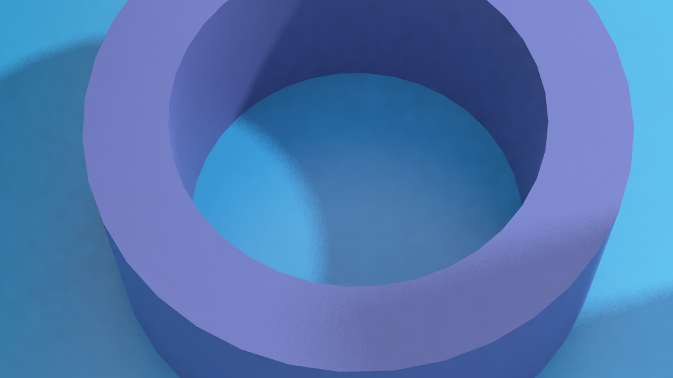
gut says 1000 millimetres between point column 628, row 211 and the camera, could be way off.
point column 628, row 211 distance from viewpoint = 342 millimetres
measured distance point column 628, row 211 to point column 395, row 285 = 83 millimetres
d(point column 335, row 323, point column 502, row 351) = 33 millimetres
